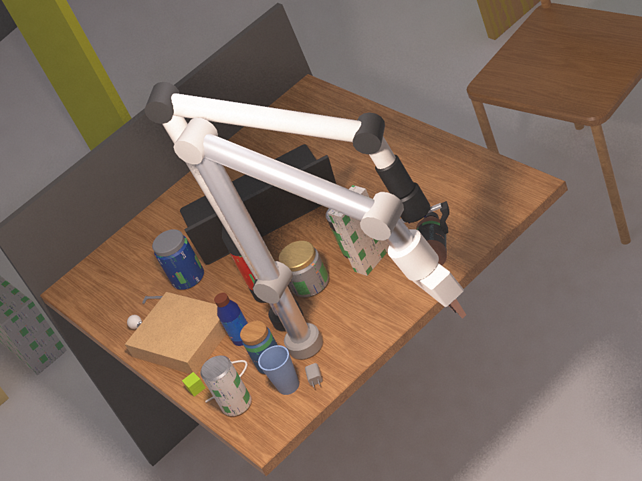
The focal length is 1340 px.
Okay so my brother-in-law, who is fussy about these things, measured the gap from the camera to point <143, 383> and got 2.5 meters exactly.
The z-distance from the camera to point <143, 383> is 2.5 meters.
